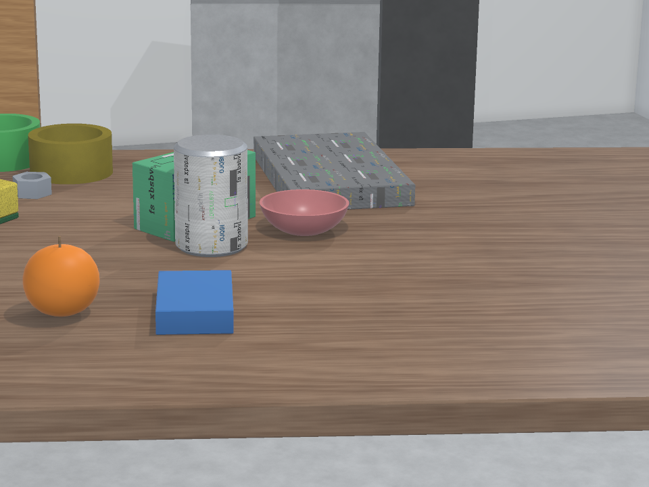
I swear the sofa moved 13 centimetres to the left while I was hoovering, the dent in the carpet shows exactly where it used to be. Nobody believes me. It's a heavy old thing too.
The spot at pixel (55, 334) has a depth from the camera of 134 centimetres.
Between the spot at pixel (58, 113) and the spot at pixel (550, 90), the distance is 187 centimetres.
